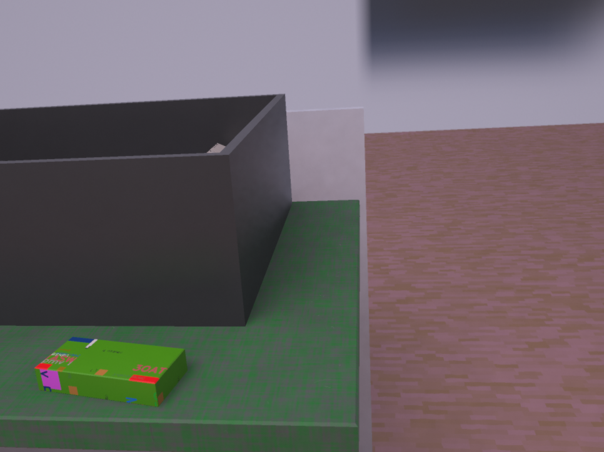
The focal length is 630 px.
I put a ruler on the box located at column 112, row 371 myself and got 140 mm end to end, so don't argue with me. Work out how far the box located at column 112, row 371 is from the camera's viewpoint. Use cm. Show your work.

Actual size = 14.0 cm (given)
Edge pixels: (40, 363), (180, 378)
Apparent size = √((180 − 40)² + (378 − 363)²) = 141 px
Distance from the camera = focal length × actual size ÷ apparent size = 630 × 14.0 ÷ 141 = 62.6 cm
